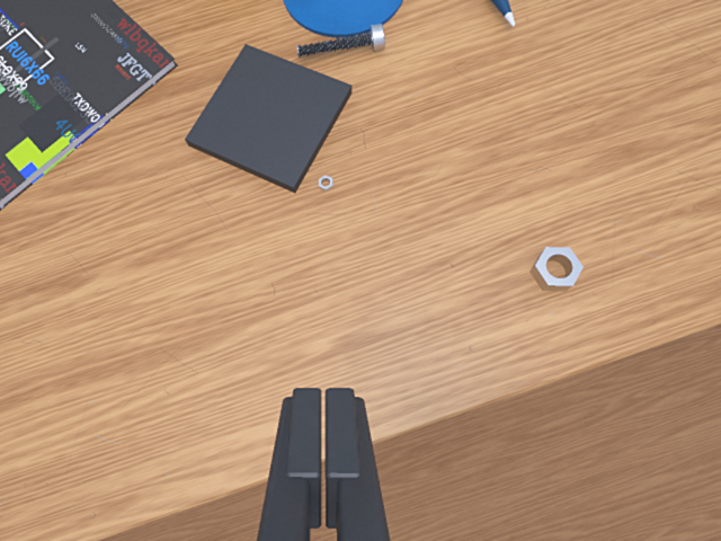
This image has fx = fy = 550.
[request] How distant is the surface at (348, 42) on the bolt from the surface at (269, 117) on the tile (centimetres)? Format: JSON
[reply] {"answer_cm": 8.4}
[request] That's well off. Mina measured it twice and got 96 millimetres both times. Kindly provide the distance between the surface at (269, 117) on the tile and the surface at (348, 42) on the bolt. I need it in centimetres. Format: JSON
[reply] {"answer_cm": 9.6}
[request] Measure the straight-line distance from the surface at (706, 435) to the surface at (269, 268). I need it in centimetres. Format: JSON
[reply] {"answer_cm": 129.2}
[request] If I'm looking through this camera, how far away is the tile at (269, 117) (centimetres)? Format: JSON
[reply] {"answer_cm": 45.9}
